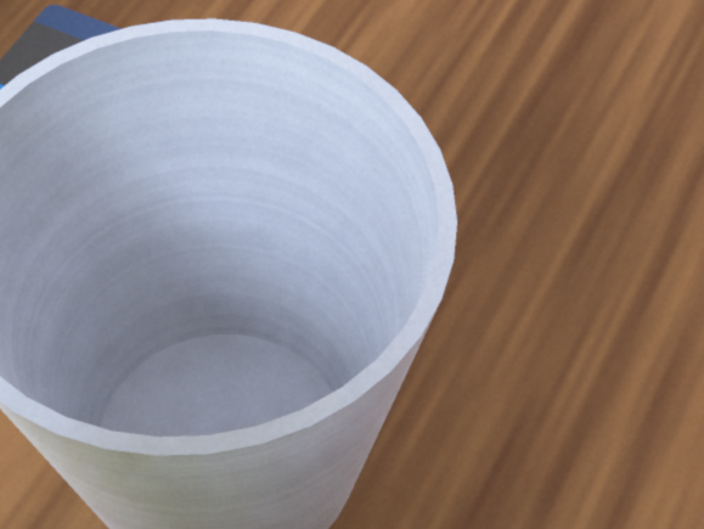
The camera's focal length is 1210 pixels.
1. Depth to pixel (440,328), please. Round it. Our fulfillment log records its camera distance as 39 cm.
39 cm.
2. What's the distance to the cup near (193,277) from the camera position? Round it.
36 cm.
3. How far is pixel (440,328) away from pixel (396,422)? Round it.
4 cm.
